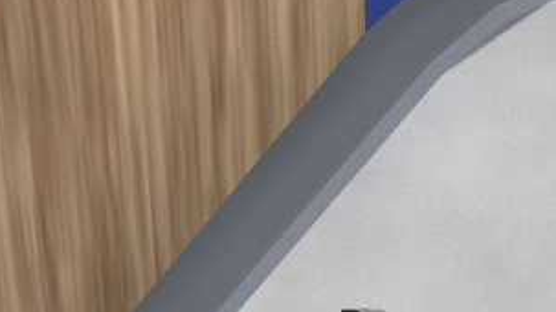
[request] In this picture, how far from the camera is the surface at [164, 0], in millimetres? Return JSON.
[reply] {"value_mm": 192}
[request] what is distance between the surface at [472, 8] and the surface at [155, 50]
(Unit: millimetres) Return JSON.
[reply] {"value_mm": 76}
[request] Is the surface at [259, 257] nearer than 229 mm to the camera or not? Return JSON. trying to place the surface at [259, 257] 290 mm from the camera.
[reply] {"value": true}
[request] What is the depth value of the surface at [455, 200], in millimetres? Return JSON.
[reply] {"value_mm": 206}
